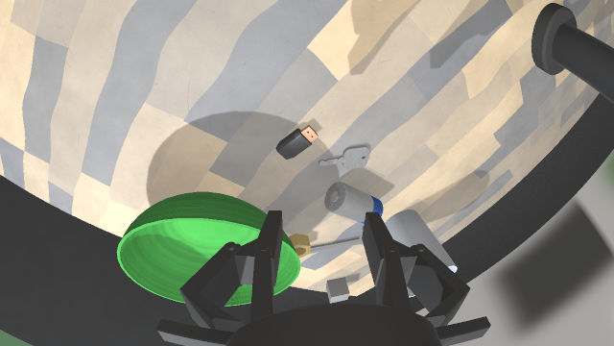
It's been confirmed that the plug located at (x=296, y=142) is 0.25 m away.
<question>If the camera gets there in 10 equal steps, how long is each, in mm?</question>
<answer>25 millimetres</answer>
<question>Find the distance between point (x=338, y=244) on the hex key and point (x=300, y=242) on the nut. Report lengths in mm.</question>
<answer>73 millimetres</answer>
